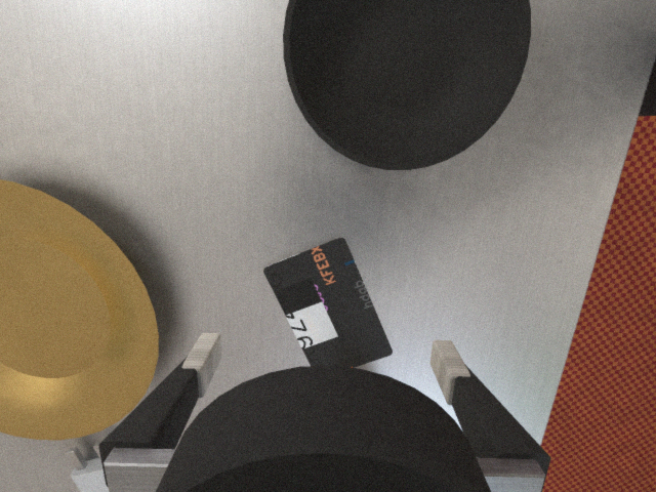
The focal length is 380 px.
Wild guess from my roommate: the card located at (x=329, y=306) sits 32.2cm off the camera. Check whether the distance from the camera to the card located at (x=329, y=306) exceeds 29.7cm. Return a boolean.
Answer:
false
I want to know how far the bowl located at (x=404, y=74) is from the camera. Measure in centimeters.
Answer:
about 19.1cm
